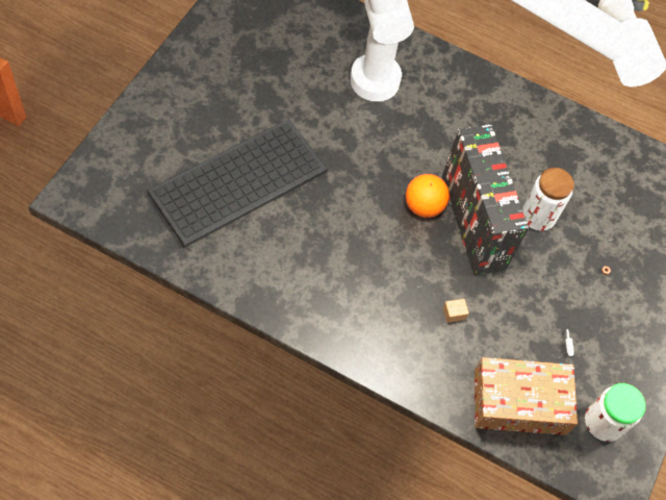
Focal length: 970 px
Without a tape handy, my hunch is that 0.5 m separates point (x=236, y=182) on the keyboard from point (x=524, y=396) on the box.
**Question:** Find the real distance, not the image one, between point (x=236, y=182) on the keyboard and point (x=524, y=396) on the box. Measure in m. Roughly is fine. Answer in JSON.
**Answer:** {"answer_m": 0.6}

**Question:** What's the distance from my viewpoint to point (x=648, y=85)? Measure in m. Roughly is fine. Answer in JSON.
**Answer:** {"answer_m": 2.7}

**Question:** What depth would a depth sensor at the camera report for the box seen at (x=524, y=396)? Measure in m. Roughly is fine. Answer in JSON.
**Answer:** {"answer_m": 1.5}

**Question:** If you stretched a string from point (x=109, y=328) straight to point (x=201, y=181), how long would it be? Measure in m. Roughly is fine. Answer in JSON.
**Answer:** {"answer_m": 0.7}

